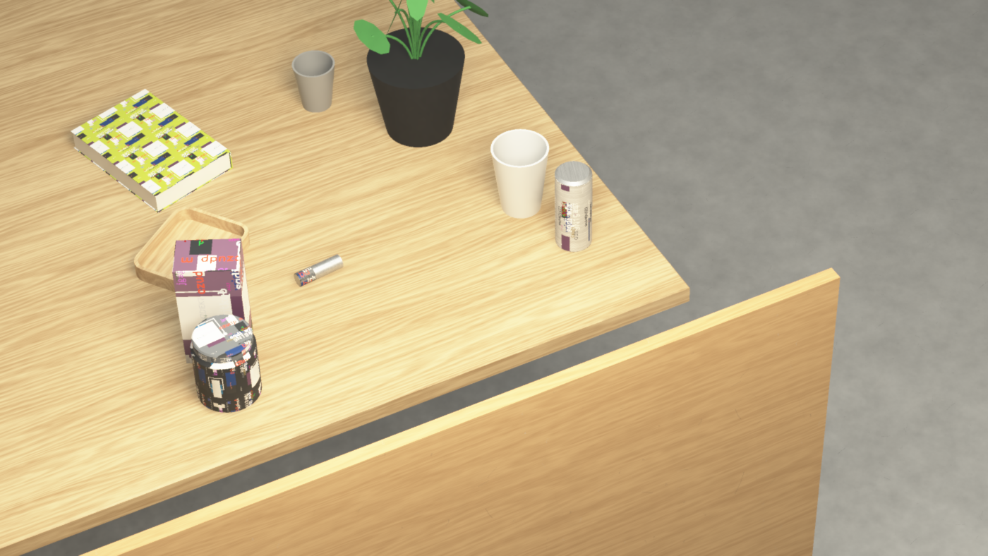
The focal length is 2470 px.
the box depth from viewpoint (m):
3.29
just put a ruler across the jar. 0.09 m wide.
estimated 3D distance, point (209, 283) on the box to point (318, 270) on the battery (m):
0.26
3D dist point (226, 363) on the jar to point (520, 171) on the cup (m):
0.56
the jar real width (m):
0.09
